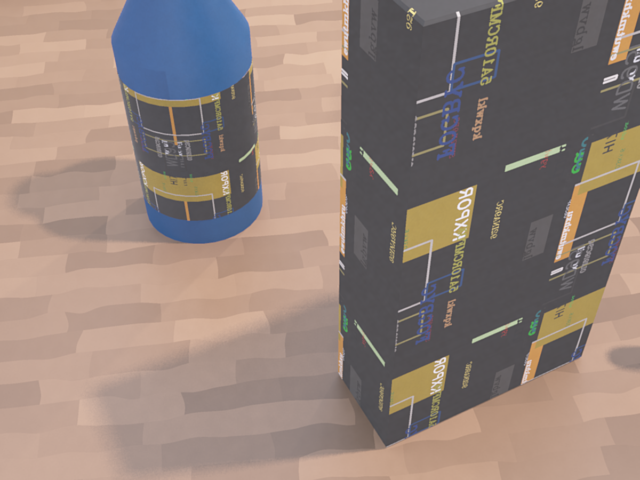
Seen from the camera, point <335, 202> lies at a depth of 0.413 m.
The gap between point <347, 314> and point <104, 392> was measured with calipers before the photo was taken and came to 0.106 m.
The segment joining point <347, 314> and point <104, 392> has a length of 0.106 m.
